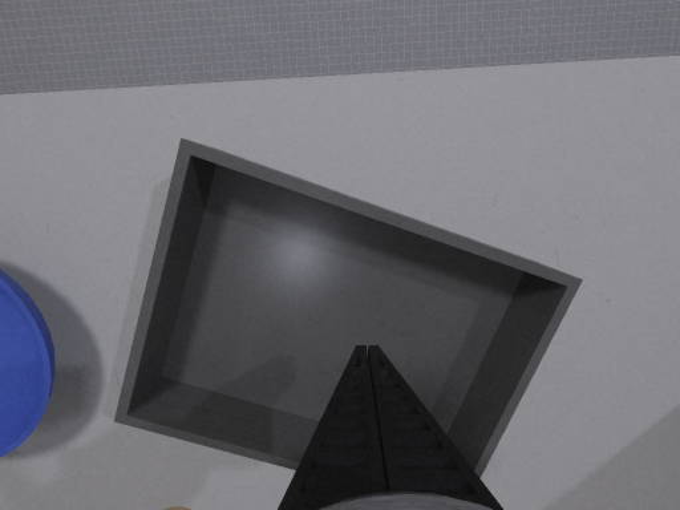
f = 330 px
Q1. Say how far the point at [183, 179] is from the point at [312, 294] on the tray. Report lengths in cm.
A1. 8.9

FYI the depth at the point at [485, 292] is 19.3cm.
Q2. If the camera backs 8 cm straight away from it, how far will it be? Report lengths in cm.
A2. 27.3

